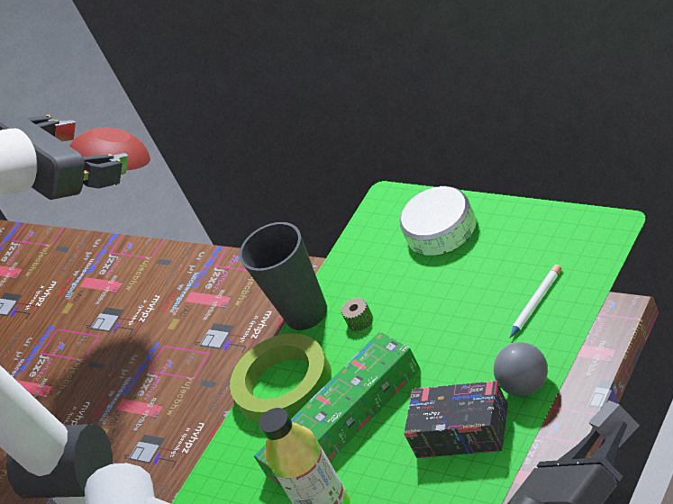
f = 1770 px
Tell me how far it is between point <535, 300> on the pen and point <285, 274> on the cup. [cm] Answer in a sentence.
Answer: From point <535, 300> on the pen to point <285, 274> on the cup it is 28 cm.
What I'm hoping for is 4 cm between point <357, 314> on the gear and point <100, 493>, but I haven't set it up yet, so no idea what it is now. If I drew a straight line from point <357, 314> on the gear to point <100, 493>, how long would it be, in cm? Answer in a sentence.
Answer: In the real scene, point <357, 314> on the gear and point <100, 493> are separated by 57 cm, point to point.
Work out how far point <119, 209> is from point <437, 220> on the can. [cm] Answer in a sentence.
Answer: The 3D distance between point <437, 220> on the can and point <119, 209> comes to 197 cm.
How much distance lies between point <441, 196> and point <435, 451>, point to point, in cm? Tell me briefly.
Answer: Going straight from point <441, 196> to point <435, 451> covers 35 cm.
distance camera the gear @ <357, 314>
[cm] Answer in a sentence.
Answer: The distance between the lens and the gear @ <357, 314> is 198 cm.
